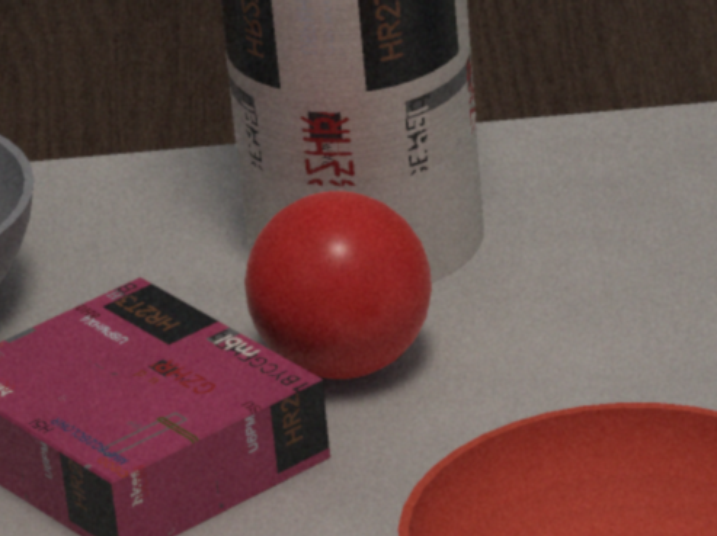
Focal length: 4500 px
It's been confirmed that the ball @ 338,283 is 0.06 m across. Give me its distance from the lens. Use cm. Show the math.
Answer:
Real span: about 6.0 cm, as given
Edge pixels: (258, 238), (419, 328)
Span in pixels = sqrt((419 - 258)^2 + (328 - 238)^2) = 184 px
Depth = focal length * real span / span in pixels = 4500 * 6.0 / 184 = 146.7 cm
